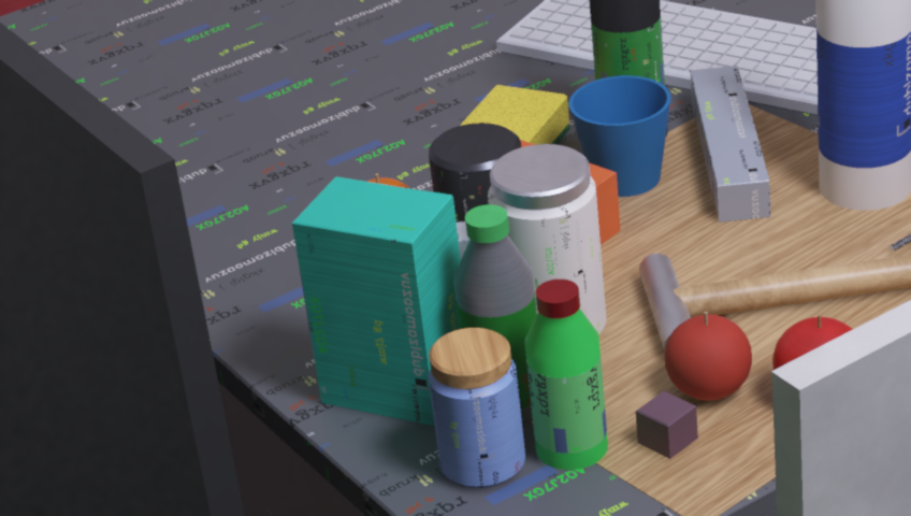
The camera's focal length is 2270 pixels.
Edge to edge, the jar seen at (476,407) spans 0.06 m.
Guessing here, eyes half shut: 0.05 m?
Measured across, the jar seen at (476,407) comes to 0.06 m.
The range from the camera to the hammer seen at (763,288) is 1.74 m.
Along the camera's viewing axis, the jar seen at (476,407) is 1.56 m out.
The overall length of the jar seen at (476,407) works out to 0.11 m.
